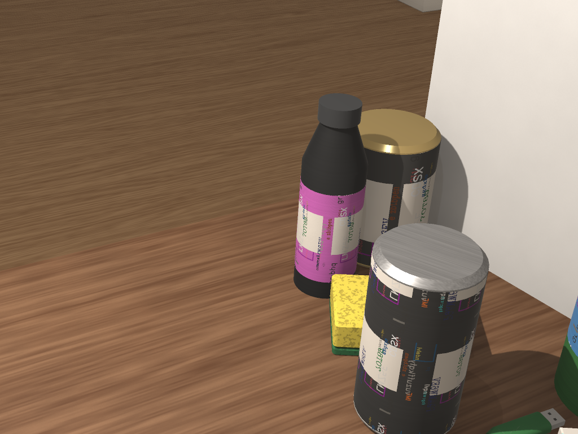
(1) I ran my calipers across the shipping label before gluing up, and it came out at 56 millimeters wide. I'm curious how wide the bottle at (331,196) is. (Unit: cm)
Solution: 4.6
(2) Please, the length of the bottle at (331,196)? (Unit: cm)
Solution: 15.5
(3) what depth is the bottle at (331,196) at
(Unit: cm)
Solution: 58.8
